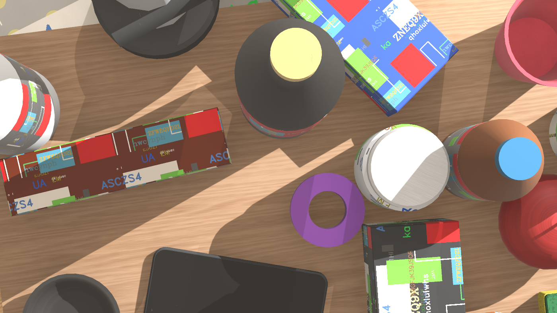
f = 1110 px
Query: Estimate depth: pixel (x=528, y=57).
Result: 37.2 in.
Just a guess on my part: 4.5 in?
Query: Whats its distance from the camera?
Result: 37.2 in.
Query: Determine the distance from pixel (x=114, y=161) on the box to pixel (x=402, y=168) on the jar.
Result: 9.3 in.
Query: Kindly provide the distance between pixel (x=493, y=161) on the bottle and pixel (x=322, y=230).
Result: 7.4 in.
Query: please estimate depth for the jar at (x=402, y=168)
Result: 33.3 in.
